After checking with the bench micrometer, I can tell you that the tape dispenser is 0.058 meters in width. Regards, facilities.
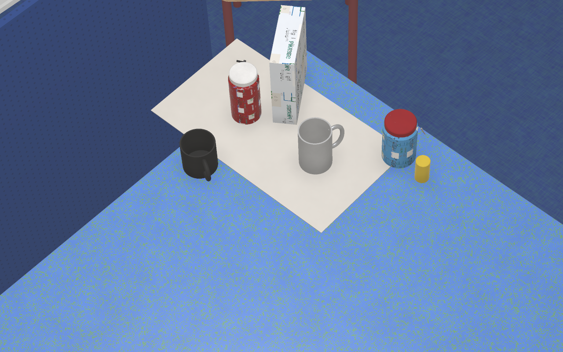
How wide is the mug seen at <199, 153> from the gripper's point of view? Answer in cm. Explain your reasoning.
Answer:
Depth: about 305.3 cm
Endpoints: (181, 157), (216, 153)
Span in the image = sqrt((216 - 181)^2 + (157 - 153)^2) = 35 px
Focal length: about 1380 px
Physical span = depth * span in the image / focal length = 305.3 * 35 / 1380 = 7.7 cm
